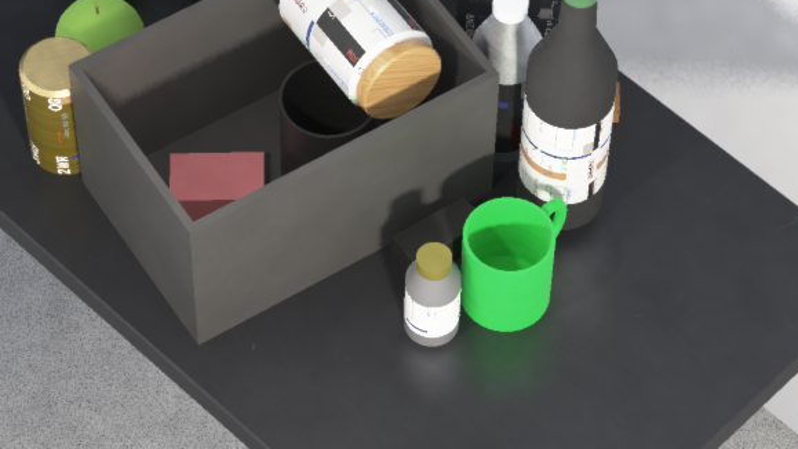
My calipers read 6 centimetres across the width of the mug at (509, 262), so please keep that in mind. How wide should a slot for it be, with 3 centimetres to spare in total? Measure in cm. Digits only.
9
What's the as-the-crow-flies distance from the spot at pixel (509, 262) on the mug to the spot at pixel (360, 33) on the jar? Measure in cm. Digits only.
20
